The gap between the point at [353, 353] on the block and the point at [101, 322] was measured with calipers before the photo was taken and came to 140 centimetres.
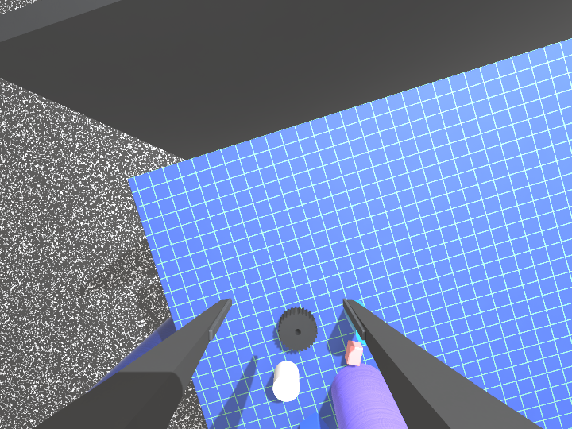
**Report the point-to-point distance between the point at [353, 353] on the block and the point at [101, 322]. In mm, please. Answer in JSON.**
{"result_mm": 1400}

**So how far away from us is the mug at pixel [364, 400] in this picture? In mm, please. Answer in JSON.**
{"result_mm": 299}

